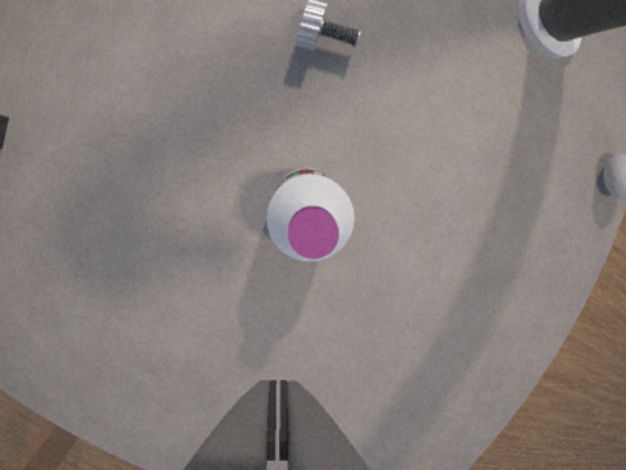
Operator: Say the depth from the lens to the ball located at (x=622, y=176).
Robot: approx. 12.4 inches
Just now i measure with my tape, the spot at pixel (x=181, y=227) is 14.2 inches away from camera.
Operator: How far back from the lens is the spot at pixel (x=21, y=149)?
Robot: approx. 12.9 inches
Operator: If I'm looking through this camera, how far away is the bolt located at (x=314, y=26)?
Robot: approx. 10.9 inches
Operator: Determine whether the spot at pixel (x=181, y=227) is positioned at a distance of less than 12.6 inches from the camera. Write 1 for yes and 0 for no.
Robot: 0
